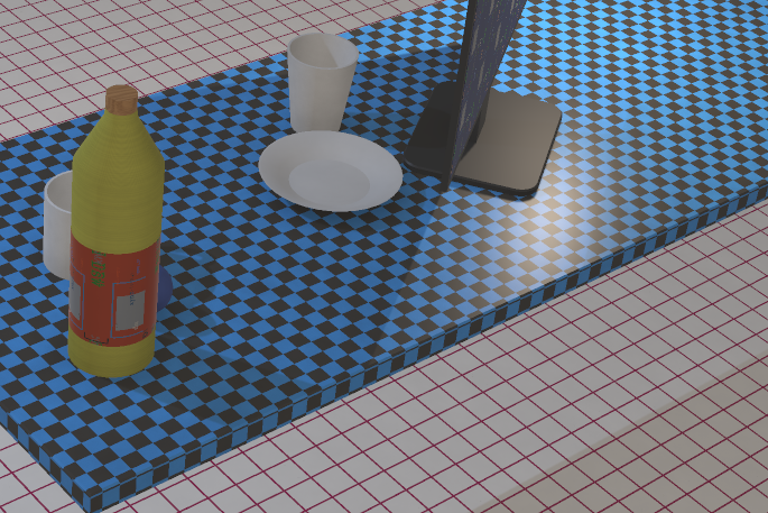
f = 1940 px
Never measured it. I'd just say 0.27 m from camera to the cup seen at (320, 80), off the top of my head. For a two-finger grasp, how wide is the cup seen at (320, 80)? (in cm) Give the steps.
Distance from the camera ≈ 233.8 cm
Edge pixels: (289, 83), (351, 81)
Size in the image = √((351 - 289)² + (83 - 81)²) = 62 px
Actual size = distance from the camera × size in the image / focal length = 233.8 × 62 / 1940 = 7.5 cm
